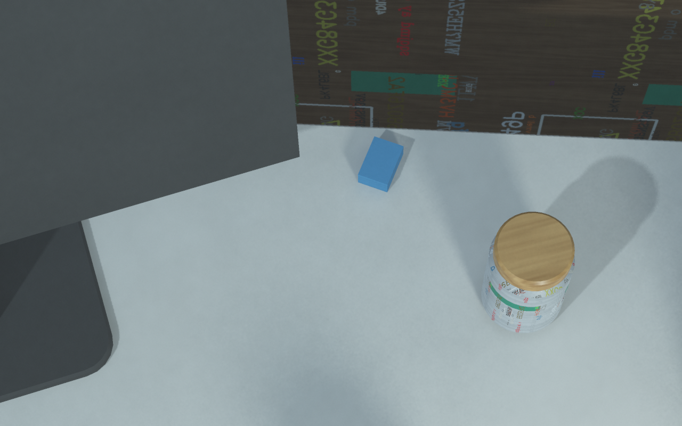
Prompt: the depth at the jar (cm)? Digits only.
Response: 101

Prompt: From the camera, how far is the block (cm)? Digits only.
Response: 113.9

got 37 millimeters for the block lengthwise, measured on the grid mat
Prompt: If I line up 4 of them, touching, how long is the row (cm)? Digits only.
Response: 14.8

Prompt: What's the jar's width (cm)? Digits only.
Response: 5.6

